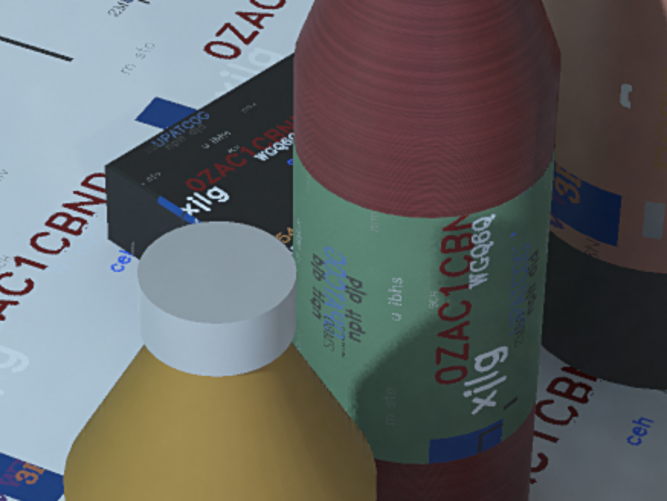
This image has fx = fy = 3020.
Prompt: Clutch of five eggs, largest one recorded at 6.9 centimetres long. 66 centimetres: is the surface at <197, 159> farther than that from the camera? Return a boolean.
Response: True

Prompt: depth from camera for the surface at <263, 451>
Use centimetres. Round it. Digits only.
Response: 57

